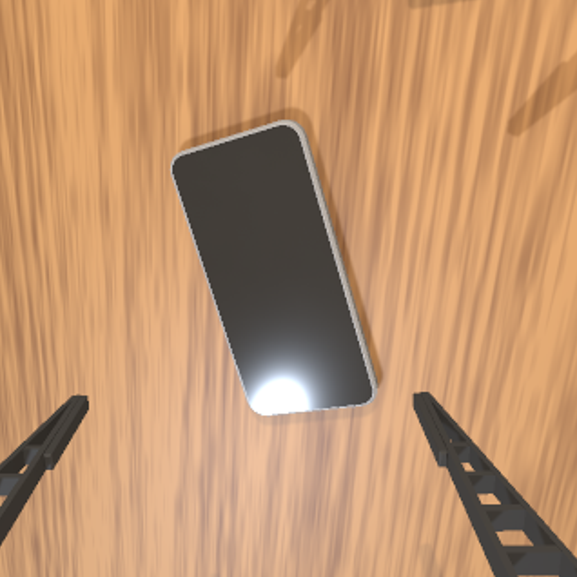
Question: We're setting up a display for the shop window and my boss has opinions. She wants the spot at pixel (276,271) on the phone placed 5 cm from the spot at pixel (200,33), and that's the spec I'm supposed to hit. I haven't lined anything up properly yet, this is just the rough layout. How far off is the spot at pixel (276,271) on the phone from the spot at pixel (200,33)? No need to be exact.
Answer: Approx. 12 cm.

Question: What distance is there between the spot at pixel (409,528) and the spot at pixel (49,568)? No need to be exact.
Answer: Approx. 26 cm.

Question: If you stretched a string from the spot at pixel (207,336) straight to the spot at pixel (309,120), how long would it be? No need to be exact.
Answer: Approx. 13 cm.

